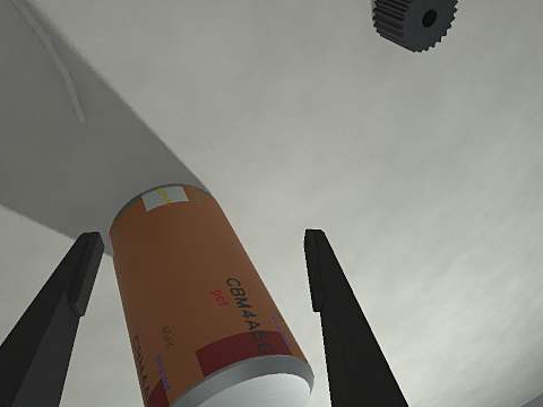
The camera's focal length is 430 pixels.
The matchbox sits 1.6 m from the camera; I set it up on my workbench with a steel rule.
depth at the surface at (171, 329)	0.163 m.
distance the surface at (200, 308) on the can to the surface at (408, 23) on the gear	0.163 m.
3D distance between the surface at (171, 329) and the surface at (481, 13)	0.244 m.
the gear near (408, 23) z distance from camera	0.211 m.
